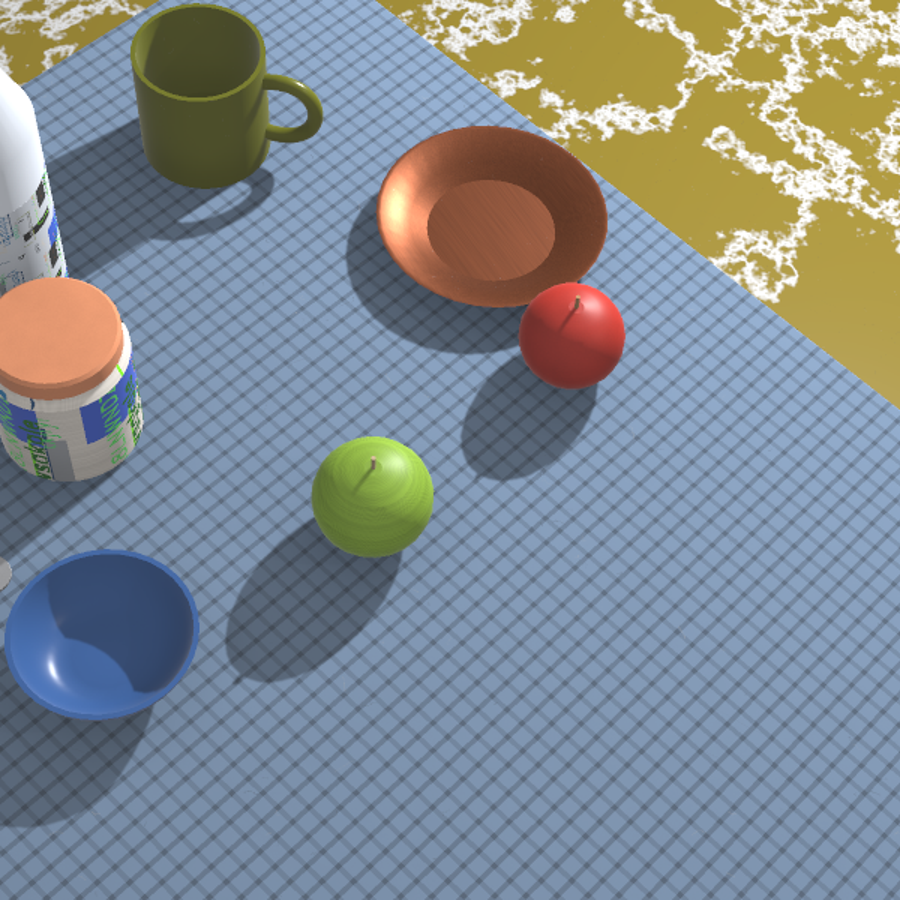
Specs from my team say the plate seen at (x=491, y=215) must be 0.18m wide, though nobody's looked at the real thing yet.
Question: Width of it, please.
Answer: 0.144m

